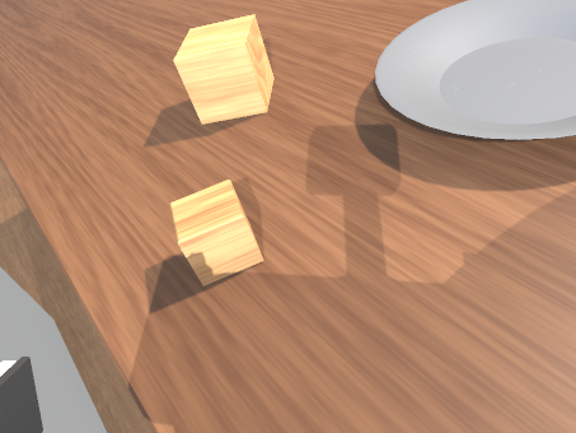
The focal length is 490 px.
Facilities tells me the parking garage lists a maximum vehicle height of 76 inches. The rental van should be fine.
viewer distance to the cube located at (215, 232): 8.8 inches
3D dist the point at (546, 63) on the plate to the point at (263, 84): 7.2 inches
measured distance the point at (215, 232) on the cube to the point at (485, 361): 4.9 inches
